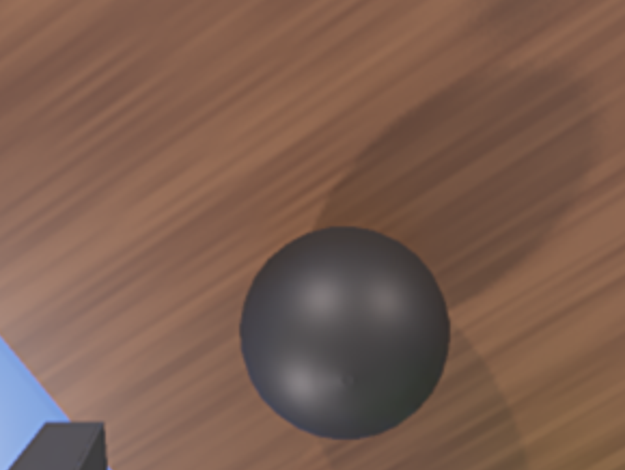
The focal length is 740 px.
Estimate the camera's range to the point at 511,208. 168 millimetres.
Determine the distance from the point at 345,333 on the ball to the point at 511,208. 58 millimetres.
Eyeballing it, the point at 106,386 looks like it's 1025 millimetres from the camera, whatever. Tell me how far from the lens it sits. 182 millimetres.
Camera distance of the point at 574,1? 155 millimetres.
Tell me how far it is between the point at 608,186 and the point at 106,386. 127 millimetres.
